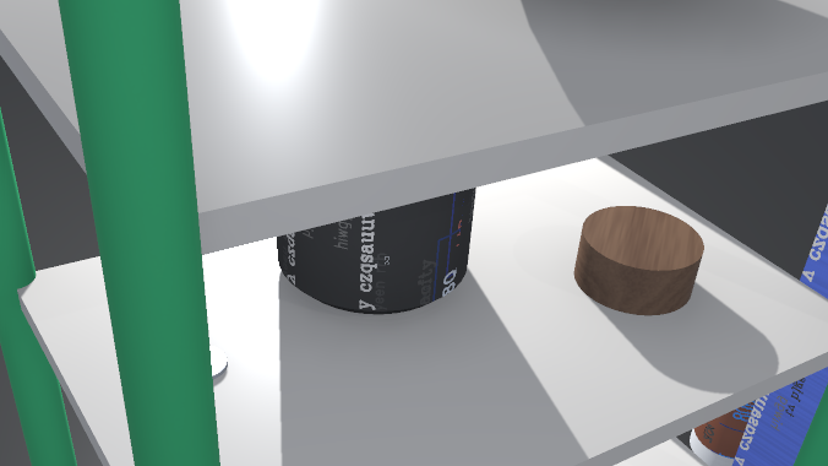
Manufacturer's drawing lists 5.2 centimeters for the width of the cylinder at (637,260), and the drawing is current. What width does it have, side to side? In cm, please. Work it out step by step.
Actual span ≈ 5.2 cm (your figure)
So the width is 5.2 cm.
